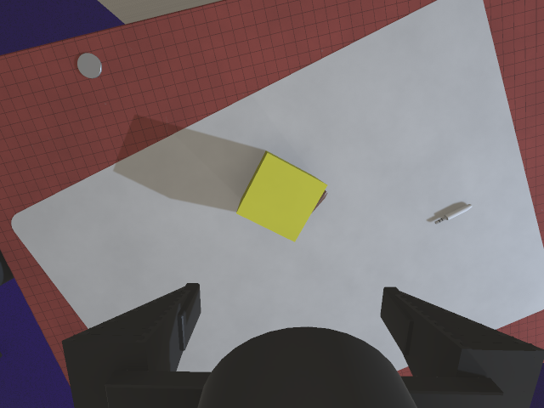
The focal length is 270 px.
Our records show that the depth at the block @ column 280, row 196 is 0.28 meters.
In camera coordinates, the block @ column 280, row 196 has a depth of 0.28 meters.
